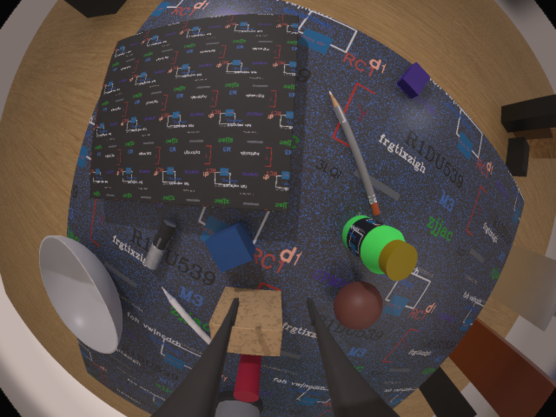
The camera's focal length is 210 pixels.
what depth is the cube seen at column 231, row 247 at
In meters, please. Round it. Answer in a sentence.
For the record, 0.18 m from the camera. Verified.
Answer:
Seen from the camera, the cube seen at column 231, row 247 lies at a depth of 0.18 m.
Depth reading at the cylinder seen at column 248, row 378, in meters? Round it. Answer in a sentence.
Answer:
The camera is separated from the cylinder seen at column 248, row 378 by 0.16 m.
